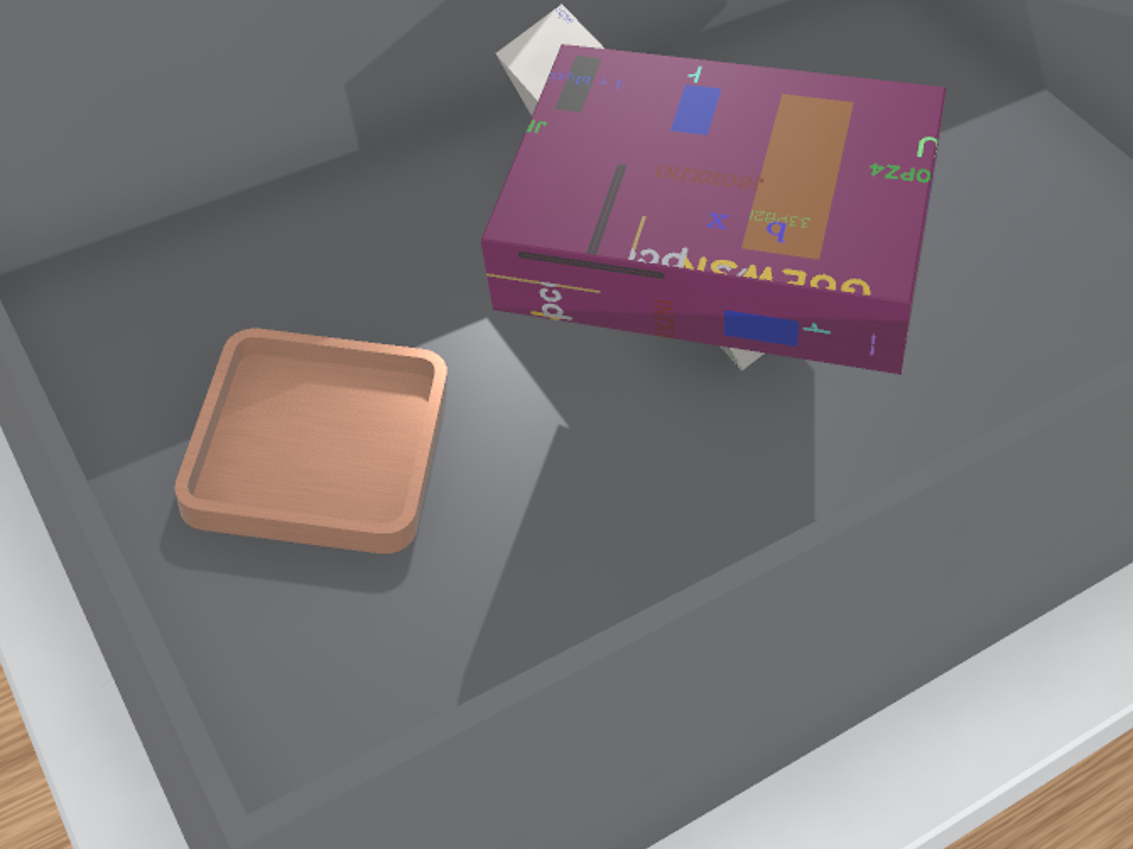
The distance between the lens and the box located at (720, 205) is 0.597 m.
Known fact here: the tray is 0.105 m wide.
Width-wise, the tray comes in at 0.105 m.
